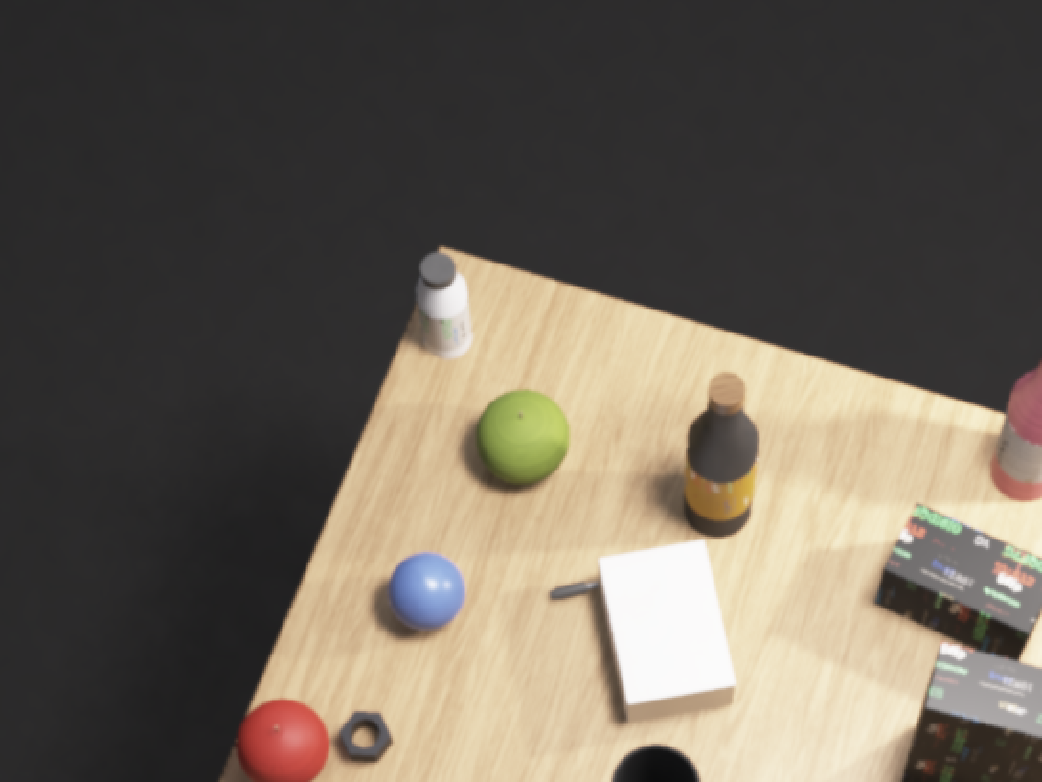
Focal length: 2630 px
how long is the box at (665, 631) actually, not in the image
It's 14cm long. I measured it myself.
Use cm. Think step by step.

Physical size ≈ 14.0 cm, as given
No estimate is needed, so the answer is 14.0 cm.
